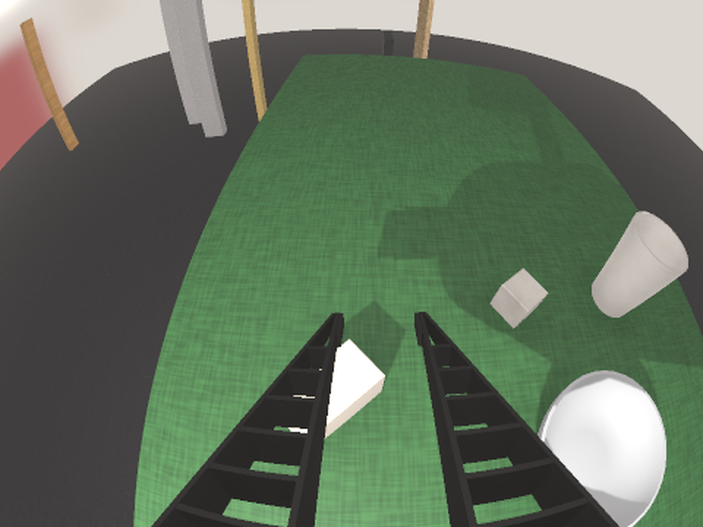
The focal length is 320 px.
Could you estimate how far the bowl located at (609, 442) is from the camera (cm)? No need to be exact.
Approximately 18 cm.
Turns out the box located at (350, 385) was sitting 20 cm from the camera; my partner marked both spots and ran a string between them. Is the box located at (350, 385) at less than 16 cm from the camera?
No.
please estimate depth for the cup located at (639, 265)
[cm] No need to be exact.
Approximately 21 cm.
